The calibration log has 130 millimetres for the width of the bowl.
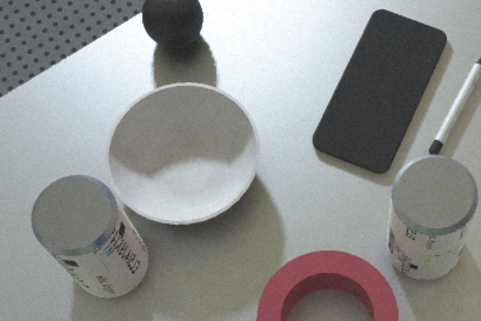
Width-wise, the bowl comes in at 130 millimetres.
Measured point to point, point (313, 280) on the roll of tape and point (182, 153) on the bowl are 175 millimetres apart.
